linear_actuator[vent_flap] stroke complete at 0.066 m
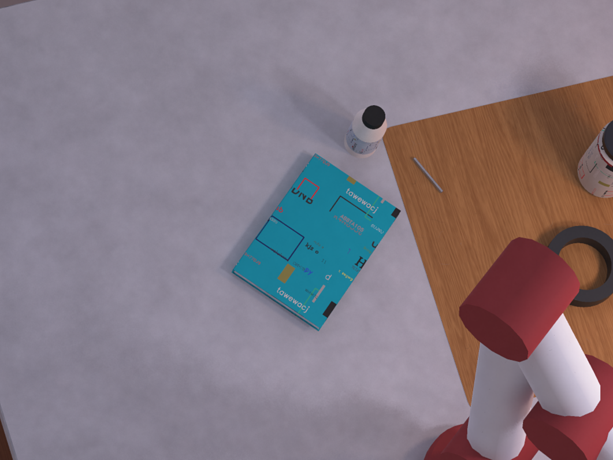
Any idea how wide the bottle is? Roughly 0.05 m
